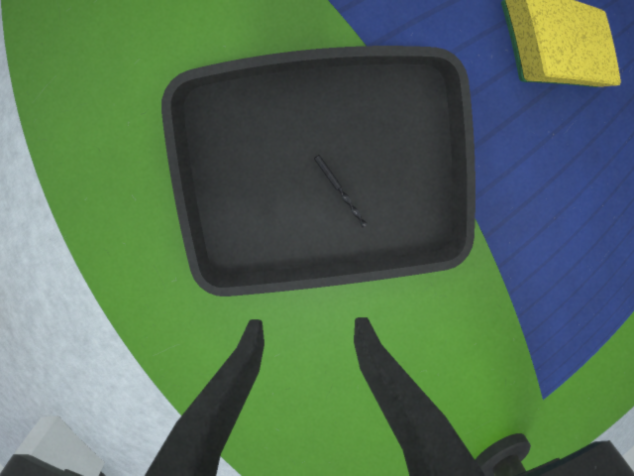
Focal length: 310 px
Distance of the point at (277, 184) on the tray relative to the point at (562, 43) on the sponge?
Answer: Measured in 3D, the distance from the point at (562, 43) on the sponge to the point at (277, 184) on the tray is 24 cm.
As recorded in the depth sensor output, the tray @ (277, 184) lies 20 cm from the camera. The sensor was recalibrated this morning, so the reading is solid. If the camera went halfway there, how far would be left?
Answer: That comes to 10 cm.
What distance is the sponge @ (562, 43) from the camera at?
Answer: The distance between the lens and the sponge @ (562, 43) is 14.5 cm.
